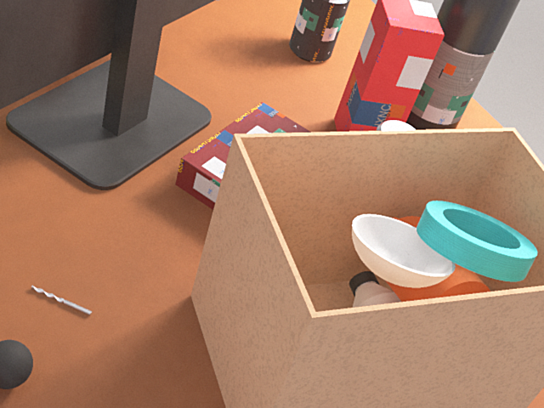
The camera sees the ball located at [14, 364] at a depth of 27.6 inches.
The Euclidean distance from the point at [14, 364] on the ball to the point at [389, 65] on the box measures 22.1 inches.
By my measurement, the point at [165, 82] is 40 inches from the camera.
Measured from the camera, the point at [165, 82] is 40 inches away.
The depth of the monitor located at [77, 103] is 37.3 inches.
